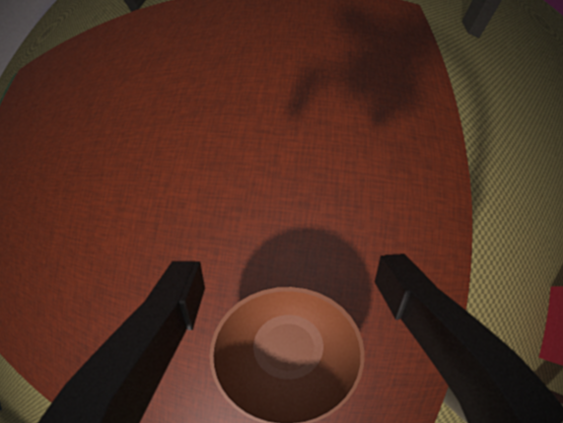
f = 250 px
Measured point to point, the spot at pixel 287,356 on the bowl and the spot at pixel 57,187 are 0.379 meters apart.
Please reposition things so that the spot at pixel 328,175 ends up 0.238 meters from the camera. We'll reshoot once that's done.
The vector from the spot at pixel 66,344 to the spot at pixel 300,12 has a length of 0.579 meters.
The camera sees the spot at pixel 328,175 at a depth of 0.239 meters.
